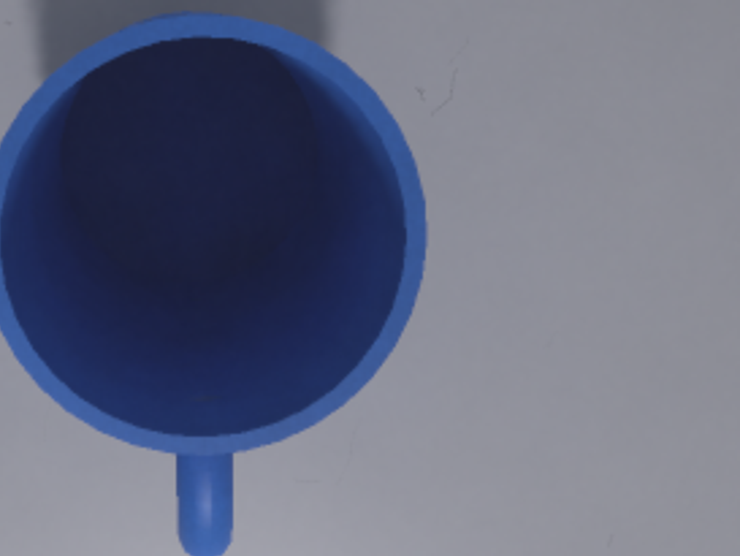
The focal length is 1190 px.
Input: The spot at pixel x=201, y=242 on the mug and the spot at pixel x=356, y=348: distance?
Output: 10.2 cm
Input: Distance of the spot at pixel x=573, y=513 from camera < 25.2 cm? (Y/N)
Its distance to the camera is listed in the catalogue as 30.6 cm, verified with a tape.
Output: N
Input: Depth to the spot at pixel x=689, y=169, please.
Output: 29.1 cm
